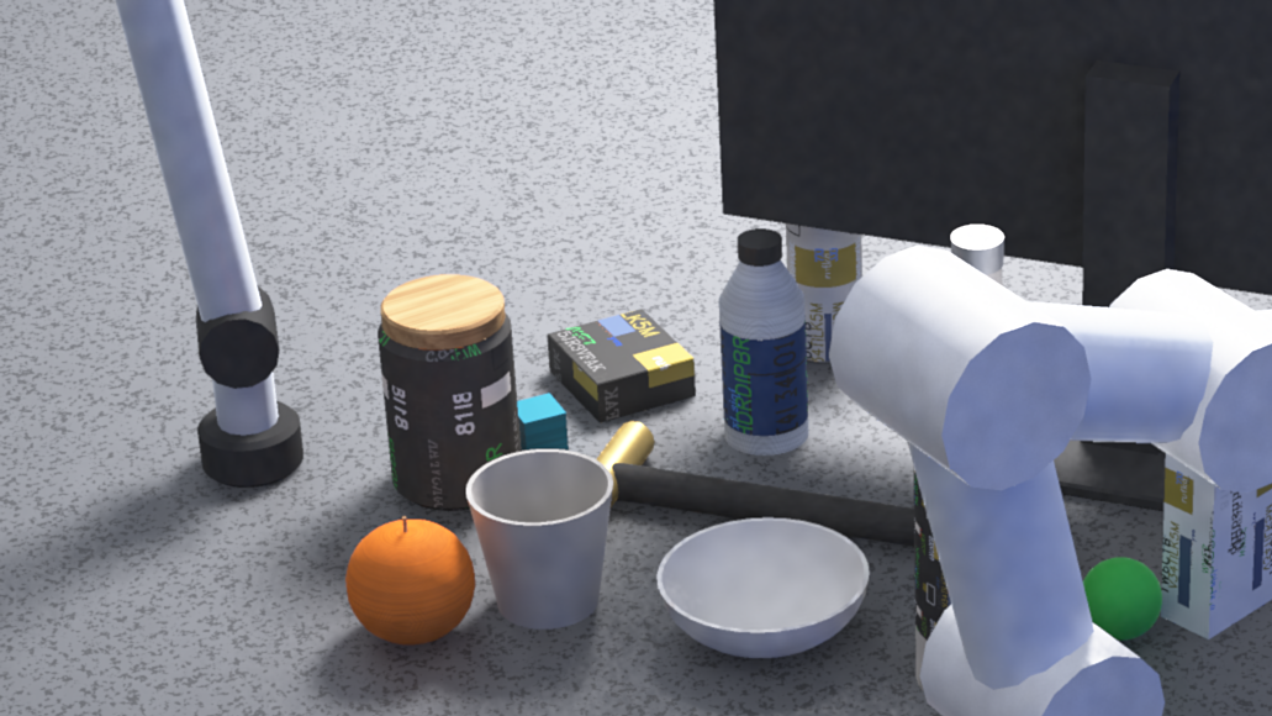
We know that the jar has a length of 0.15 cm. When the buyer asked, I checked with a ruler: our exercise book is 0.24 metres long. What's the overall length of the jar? Roughly 0.15 metres. The 0.15 cm figure must have the wrong number or unit.
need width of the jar Roughly 0.09 metres
